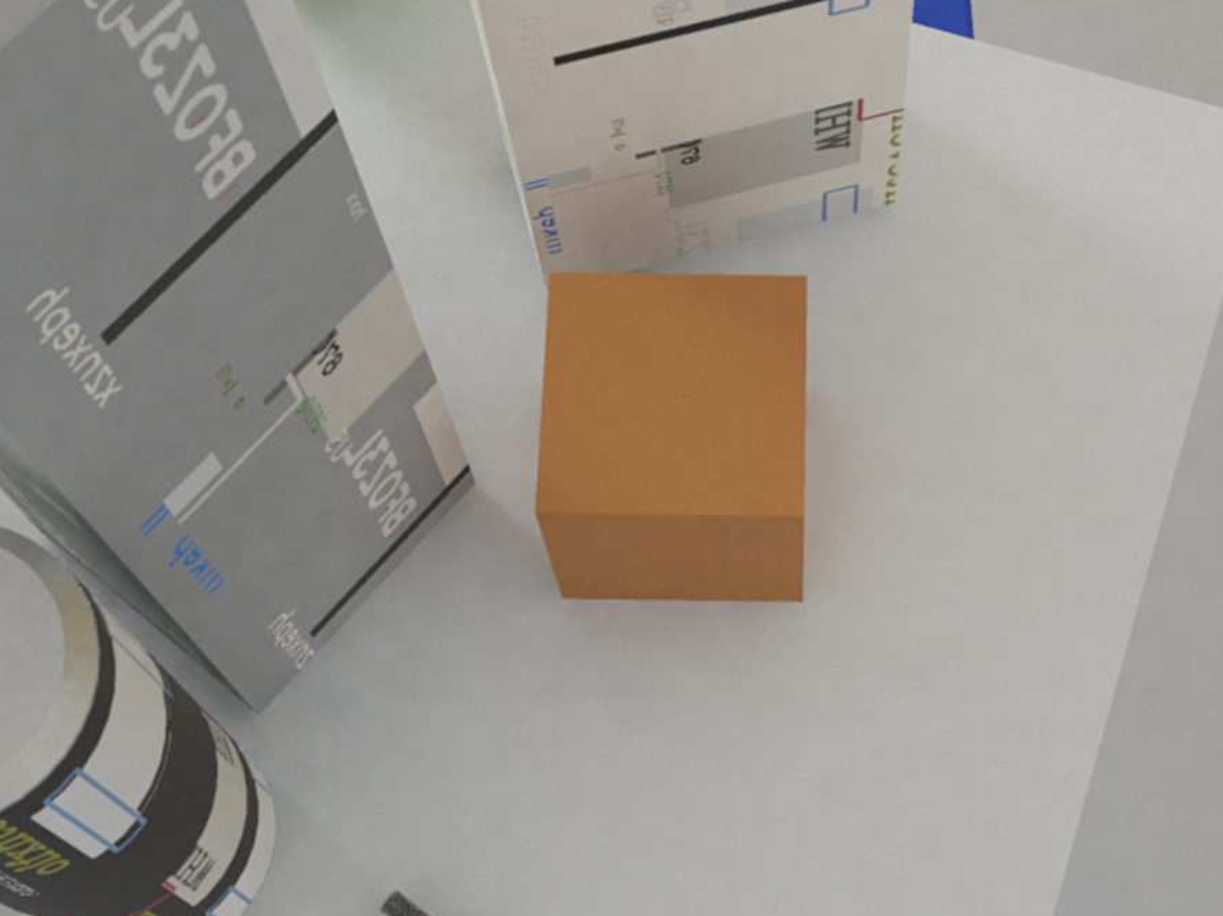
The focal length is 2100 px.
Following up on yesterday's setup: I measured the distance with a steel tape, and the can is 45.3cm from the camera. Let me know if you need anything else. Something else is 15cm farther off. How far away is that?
60.3cm

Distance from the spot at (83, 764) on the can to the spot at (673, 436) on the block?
18.7cm

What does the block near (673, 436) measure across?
7.2cm

